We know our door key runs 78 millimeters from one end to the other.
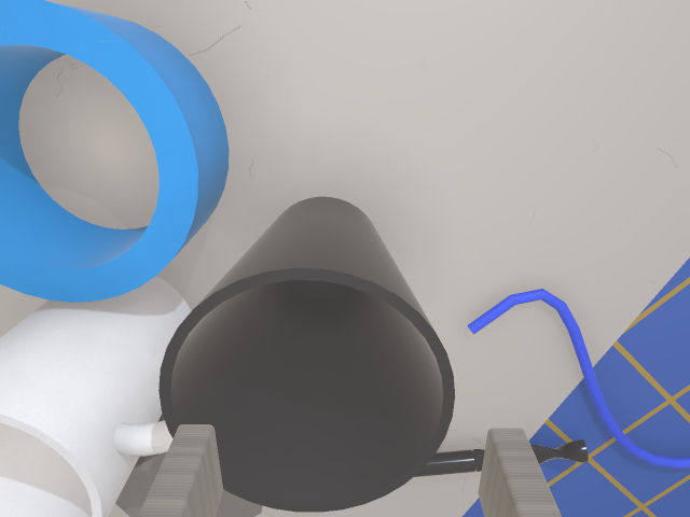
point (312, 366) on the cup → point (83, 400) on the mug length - 79 millimeters
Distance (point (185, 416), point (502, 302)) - 159 millimeters
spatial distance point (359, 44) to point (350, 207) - 65 millimeters
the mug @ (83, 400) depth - 154 millimeters
